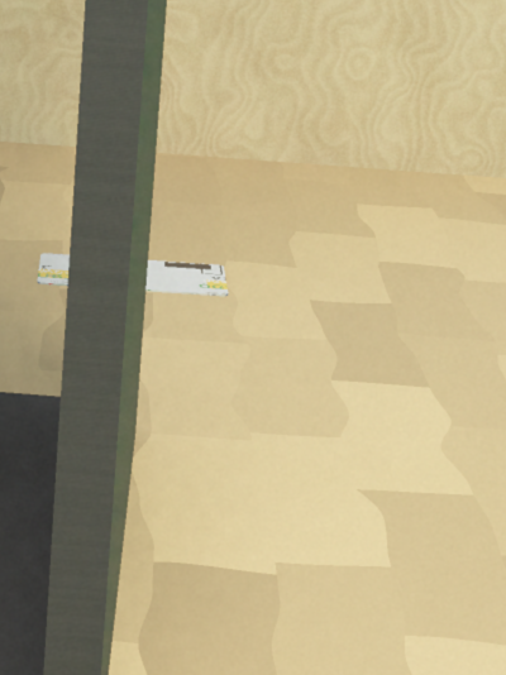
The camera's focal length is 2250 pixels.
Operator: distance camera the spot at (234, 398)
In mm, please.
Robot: around 866 millimeters
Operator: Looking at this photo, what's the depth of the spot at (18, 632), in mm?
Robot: around 605 millimeters
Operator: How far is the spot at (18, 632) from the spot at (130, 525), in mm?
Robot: around 125 millimeters
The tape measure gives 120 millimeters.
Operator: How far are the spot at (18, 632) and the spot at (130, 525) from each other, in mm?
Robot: 120 millimeters
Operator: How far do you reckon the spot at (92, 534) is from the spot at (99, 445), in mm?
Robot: around 20 millimeters
